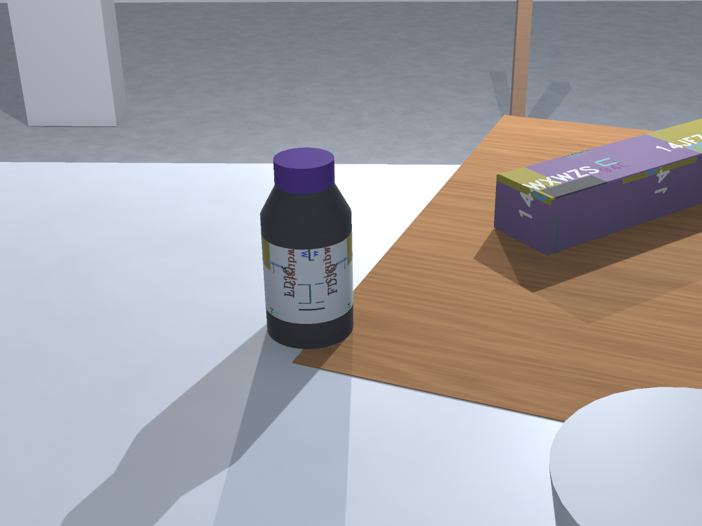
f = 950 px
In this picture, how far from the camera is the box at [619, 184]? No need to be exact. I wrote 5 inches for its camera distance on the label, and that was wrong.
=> roughly 23 inches
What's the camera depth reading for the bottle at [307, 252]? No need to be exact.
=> roughly 18 inches
